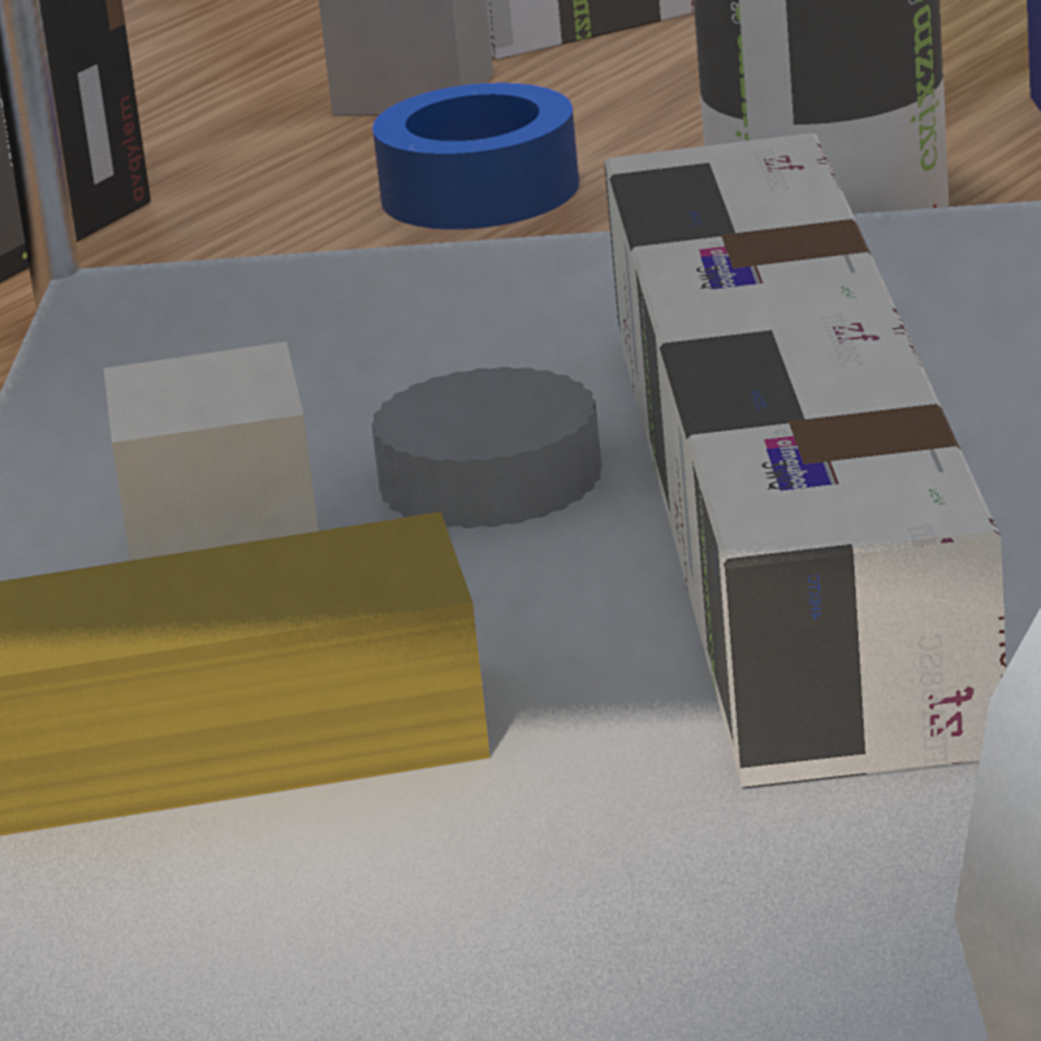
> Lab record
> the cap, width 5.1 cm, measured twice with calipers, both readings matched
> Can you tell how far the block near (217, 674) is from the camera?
72.2 cm
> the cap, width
5.1 cm
